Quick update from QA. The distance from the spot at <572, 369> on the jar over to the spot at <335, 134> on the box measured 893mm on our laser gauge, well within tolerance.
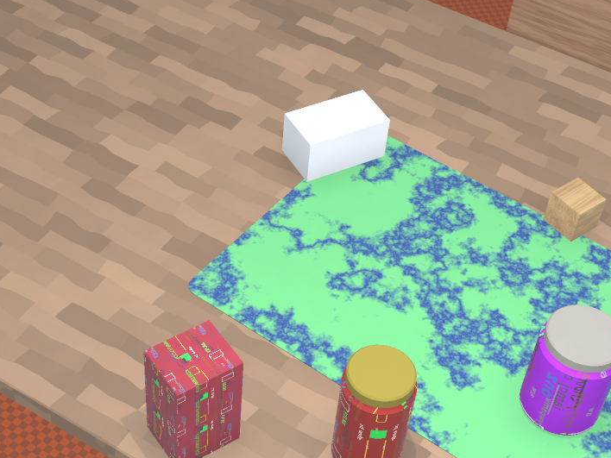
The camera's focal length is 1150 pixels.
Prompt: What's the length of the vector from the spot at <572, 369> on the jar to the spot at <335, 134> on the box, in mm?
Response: 893mm, going by the figure you gave.

